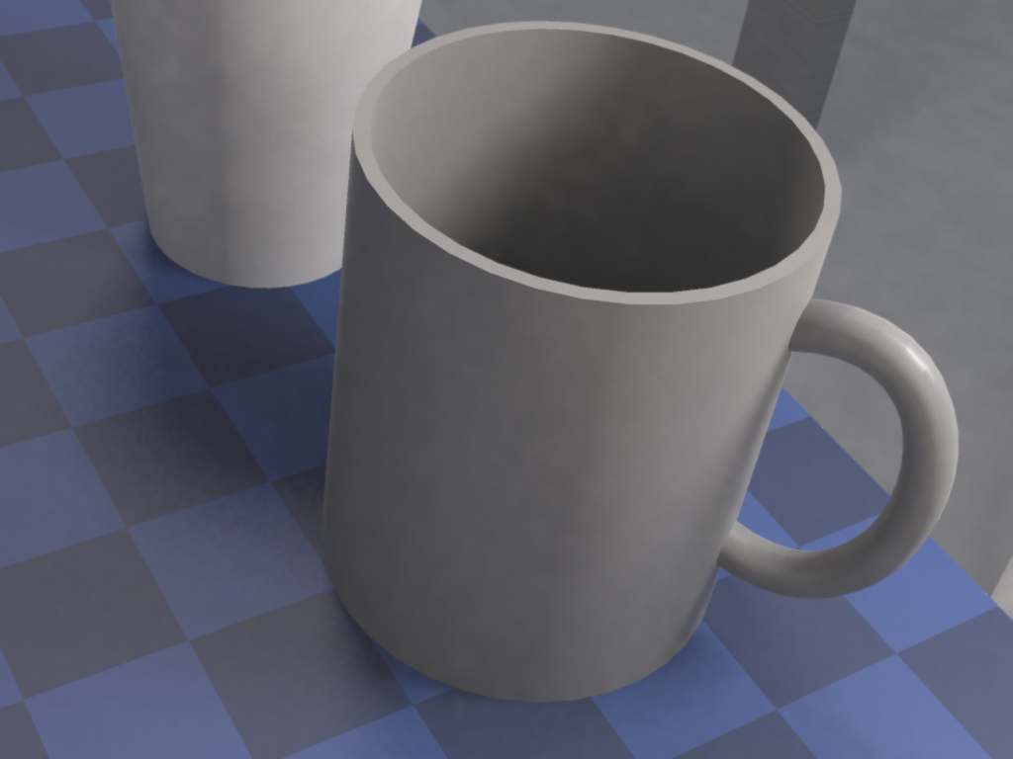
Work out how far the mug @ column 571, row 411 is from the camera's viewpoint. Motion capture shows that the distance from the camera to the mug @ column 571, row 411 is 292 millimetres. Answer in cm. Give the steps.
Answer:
Distance from the camera = 29.2 cm (from the question)
There's nothing to calculate: the depth is 29.2 cm.
